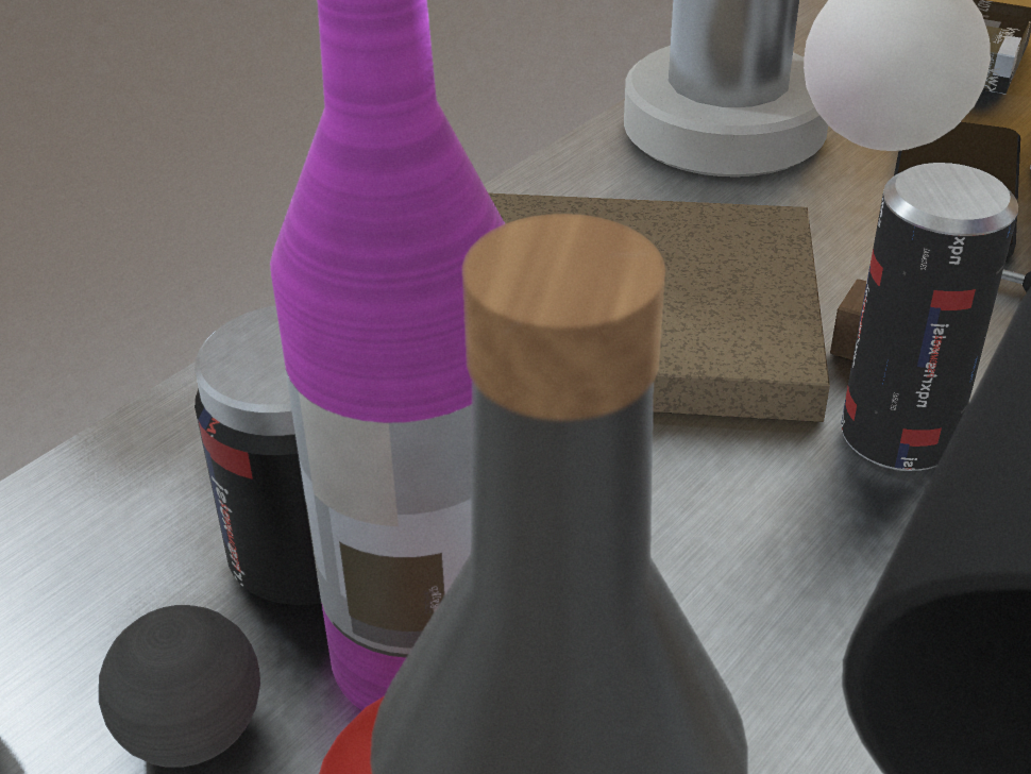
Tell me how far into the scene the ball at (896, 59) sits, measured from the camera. 39 centimetres
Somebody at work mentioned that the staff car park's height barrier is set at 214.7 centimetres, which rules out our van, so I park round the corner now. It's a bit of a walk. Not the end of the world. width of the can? 5.1 centimetres
